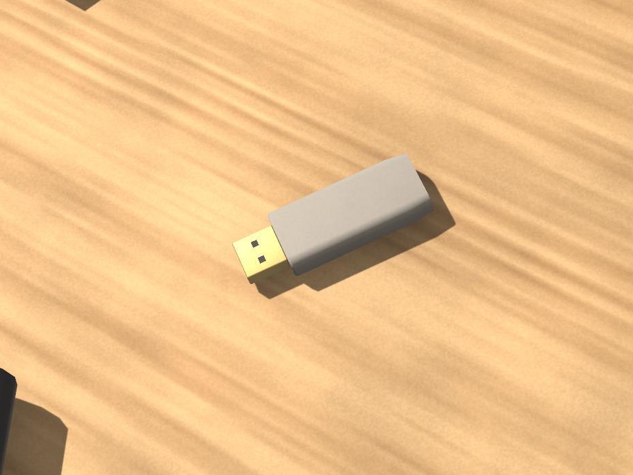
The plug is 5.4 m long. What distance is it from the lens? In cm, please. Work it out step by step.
5.4 m can't be right, so I'll go by the picture.
Actual size ≈ 5.4 cm
Endpoints: (240, 263), (421, 181)
Apparent size = √((421 - 240)² + (263 - 181)²) = 199 px
Focal length ≈ 1490 px
Depth = focal length × actual size / apparent size = 1490 × 5.4 / 199 = 40.4 cm
